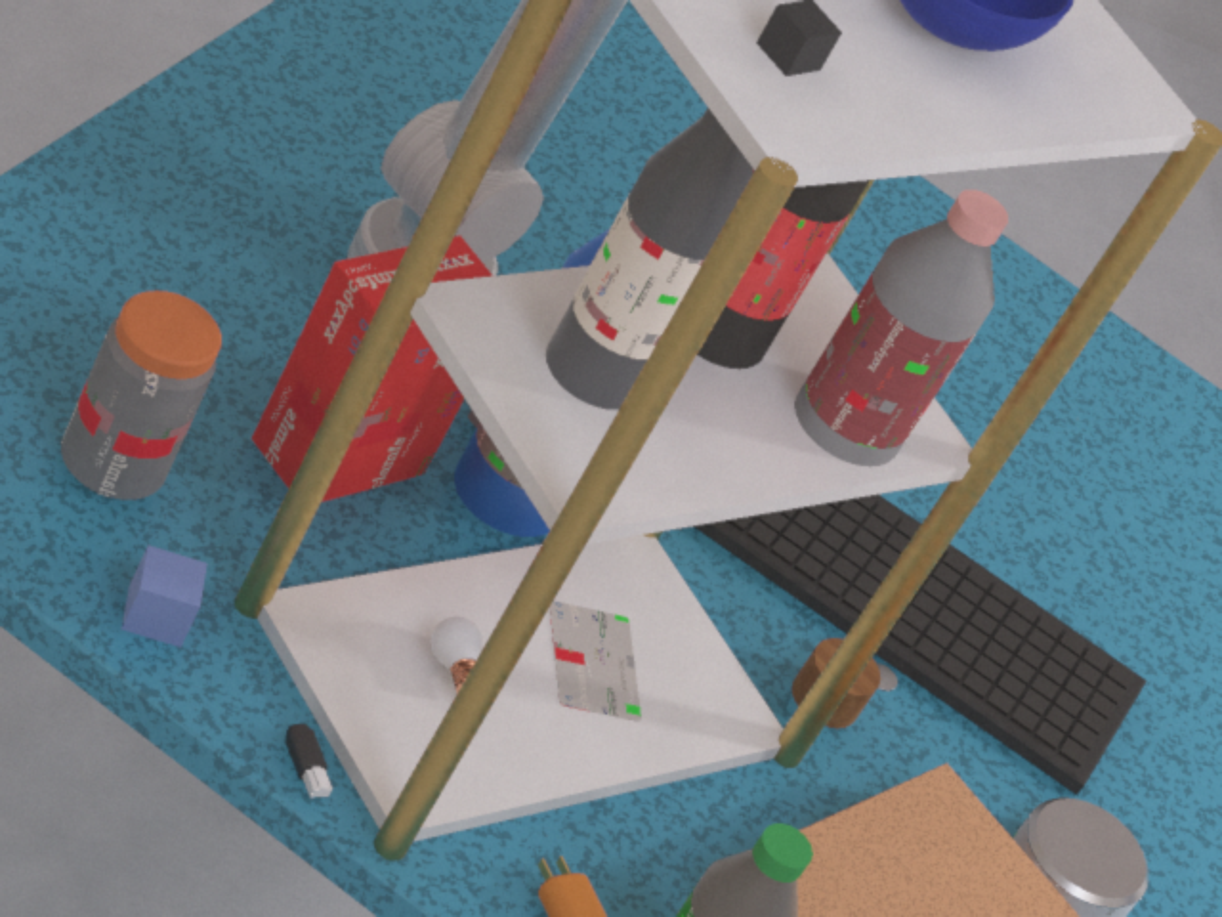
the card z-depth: 2.09 metres.
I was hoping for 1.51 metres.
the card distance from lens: 2.09 metres.
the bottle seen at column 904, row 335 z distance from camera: 1.84 metres.
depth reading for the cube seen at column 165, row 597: 1.95 metres.
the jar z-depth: 1.98 metres.
